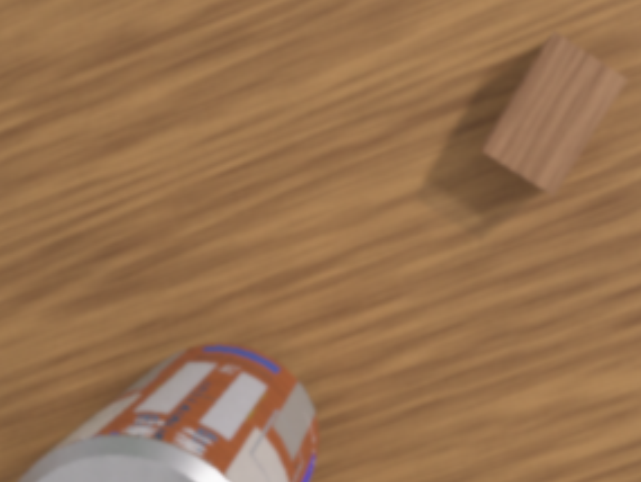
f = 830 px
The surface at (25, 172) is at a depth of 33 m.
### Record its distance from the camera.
33 m can't be right. It looks like about 33 centimeters.

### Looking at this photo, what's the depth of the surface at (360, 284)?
32 centimeters

